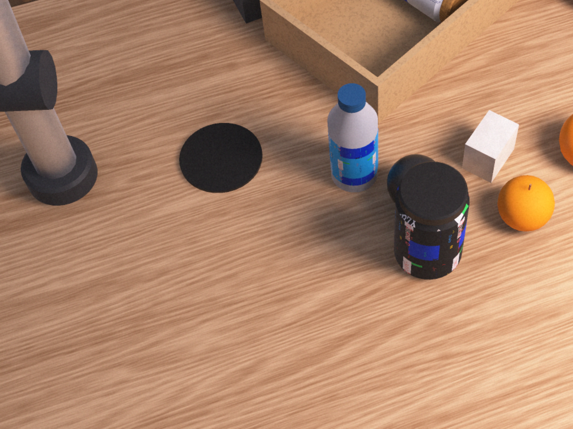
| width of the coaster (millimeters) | 99 |
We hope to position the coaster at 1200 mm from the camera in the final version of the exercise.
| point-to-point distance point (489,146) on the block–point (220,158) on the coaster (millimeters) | 321 |
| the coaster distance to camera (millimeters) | 1188 |
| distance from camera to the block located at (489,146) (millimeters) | 1140 |
